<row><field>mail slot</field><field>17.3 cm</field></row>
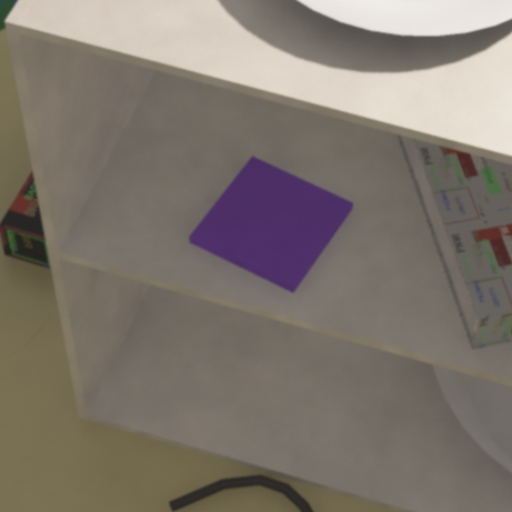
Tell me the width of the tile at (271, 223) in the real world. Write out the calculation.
Depth: about 81.0 cm
Endpoints: (220, 196), (323, 248)
Size in pixels = sqrt((323 - 220)^2 + (248 - 196)^2) = 115 px
Focal length: about 1510 px
Physical size = depth * size in pixels / focal length = 81.0 * 115 / 1510 = 6.2 cm
